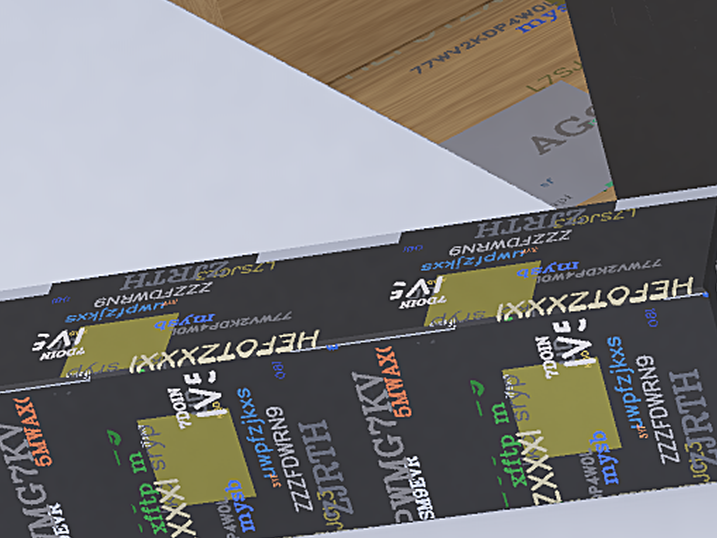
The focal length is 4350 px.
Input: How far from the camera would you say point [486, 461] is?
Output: About 81.5 cm.
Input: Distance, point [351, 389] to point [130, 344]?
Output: That's roughly 4.5 cm.
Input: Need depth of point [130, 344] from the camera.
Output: That's 82.6 cm.
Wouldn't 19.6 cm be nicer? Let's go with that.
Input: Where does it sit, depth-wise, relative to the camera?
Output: About 82.6 cm from the camera.
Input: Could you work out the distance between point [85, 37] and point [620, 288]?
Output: About 29 cm, straight-line.
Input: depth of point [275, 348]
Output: The depth is 81 cm.
